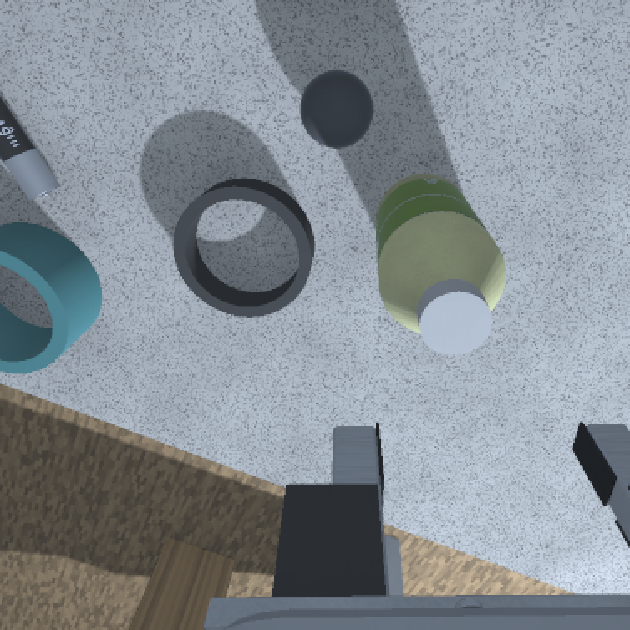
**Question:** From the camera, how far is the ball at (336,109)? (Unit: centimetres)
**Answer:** 26.4 cm

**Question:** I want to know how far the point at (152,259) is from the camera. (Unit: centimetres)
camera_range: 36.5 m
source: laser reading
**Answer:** It looks closer to 36.5 cm, so I'd double-check that 36.5 m.

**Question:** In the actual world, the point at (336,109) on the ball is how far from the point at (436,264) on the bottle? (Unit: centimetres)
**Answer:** 11 cm

